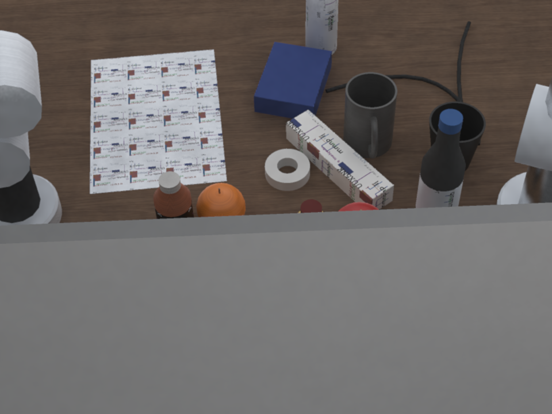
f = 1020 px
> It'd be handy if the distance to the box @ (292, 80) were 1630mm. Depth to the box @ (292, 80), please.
~1658mm
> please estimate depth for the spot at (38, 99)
~1298mm
